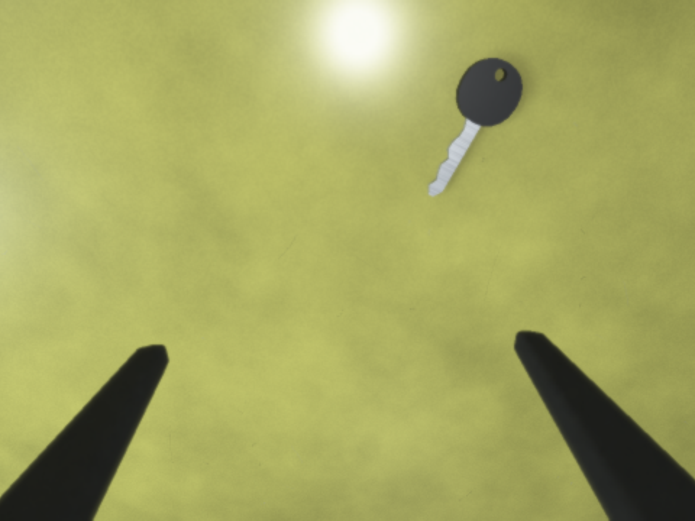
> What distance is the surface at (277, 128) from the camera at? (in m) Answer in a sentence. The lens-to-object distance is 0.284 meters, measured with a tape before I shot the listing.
That's 0.284 meters.
